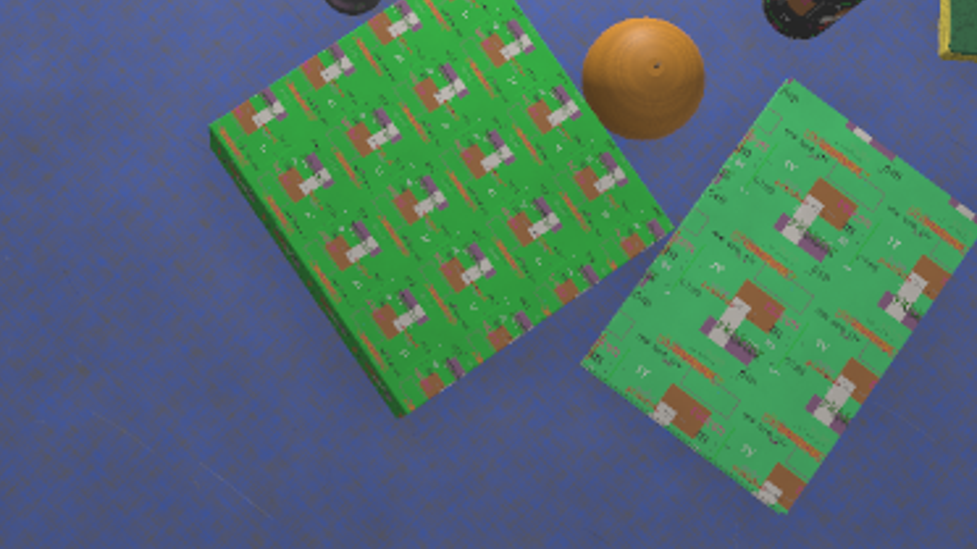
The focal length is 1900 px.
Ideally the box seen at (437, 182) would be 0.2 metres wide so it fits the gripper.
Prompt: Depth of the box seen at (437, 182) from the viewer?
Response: The box seen at (437, 182) sits about 1.22 metres away.

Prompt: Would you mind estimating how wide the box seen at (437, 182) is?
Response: roughly 0.22 metres

